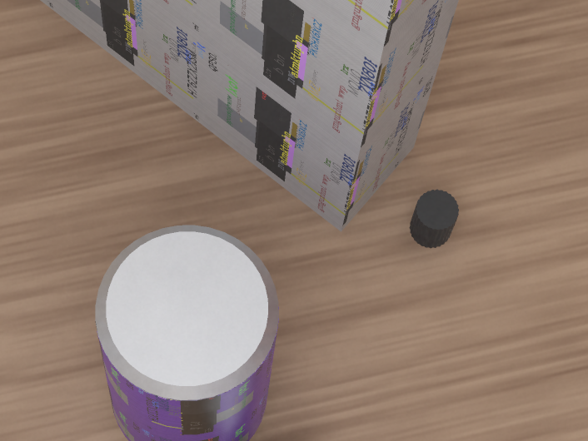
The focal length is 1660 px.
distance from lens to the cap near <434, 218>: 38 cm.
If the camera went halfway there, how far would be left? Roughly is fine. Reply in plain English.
That comes to 19 cm.

